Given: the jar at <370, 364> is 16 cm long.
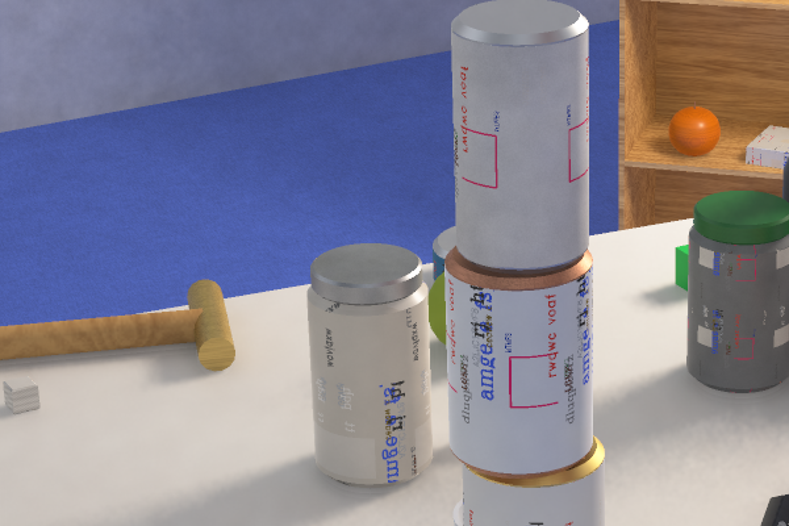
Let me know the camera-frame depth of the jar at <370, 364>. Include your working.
Real size = 16.0 cm, as given
Edges: (365, 243), (373, 486)
Size in the image = sqrt((373 - 365)^2 + (486 - 243)^2) = 243 px
Focal length: about 2460 px
Distance from the camera = focal length * real size / size in the image = 2460 * 16.0 / 243 = 162.0 cm
